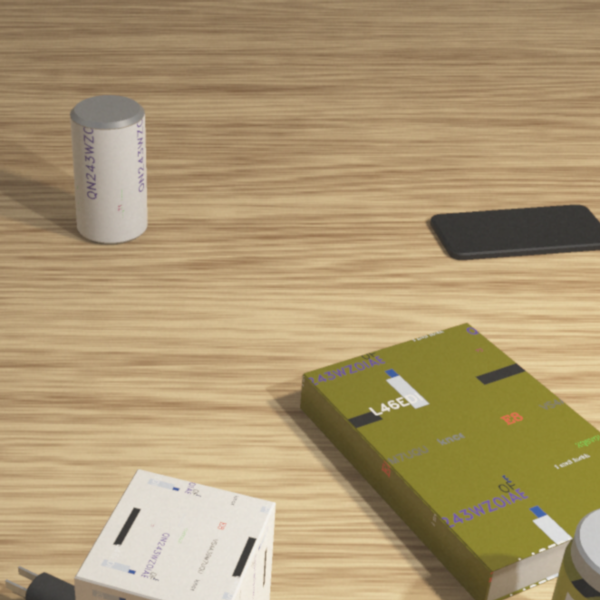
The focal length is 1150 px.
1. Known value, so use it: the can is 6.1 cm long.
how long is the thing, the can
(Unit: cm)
6.1 cm
